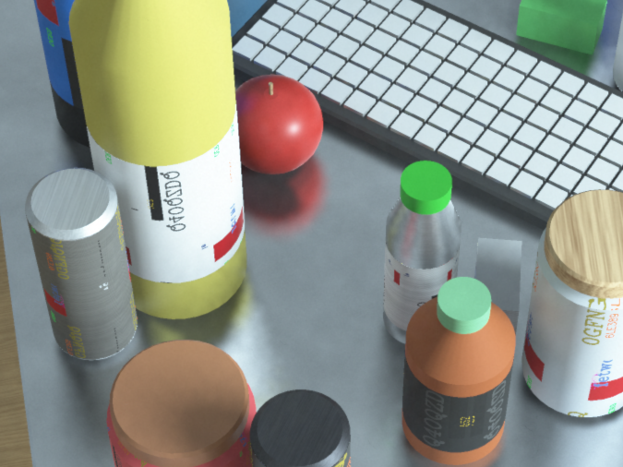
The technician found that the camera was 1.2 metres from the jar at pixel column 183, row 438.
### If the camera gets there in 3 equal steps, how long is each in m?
0.4

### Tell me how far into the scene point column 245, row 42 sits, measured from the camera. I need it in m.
1.55

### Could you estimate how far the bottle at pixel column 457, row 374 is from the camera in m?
1.225

